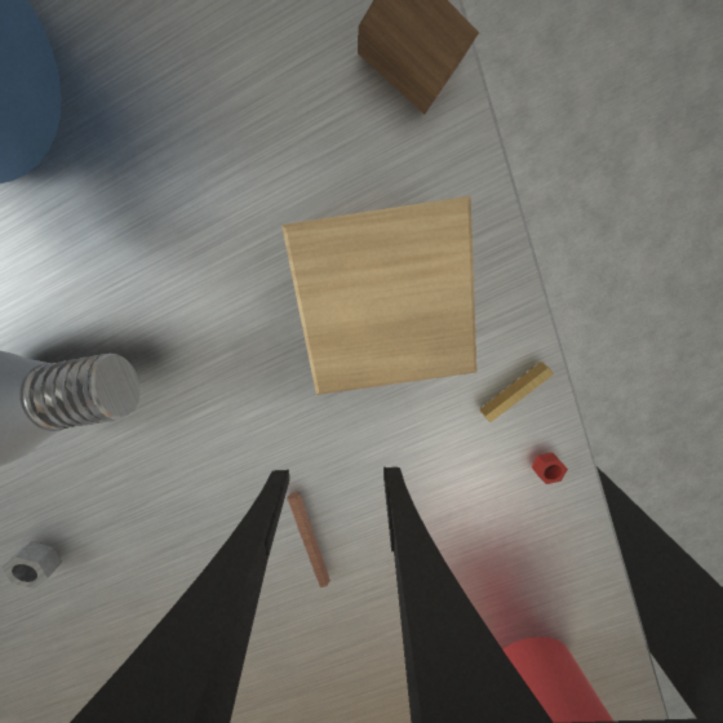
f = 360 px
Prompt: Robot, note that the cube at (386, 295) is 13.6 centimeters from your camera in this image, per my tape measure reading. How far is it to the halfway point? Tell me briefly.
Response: That comes to 6.8 centimeters.

